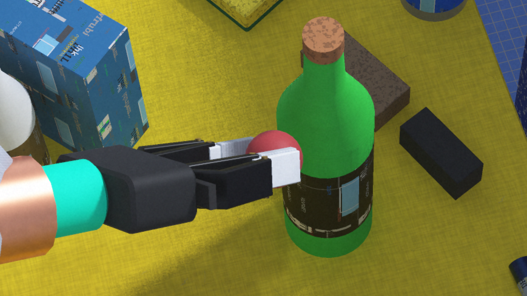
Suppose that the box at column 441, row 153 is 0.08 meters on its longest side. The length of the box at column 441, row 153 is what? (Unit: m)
0.08 meters

